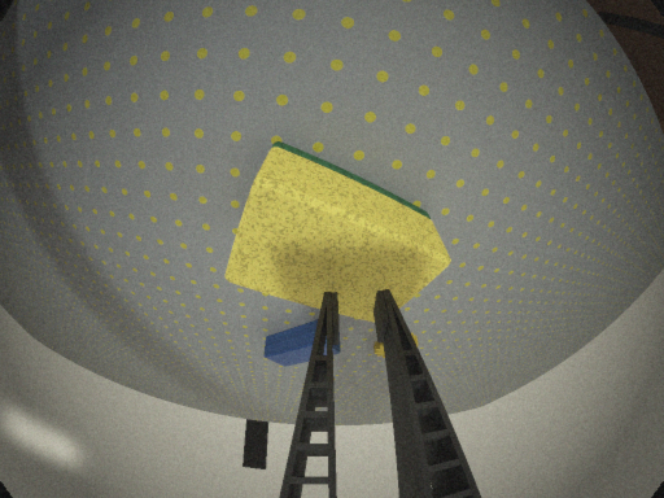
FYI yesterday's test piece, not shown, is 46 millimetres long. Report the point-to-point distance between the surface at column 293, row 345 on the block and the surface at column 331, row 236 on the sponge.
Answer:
133 millimetres
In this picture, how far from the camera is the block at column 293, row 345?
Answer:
189 millimetres
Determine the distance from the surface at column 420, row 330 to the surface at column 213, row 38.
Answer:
252 millimetres
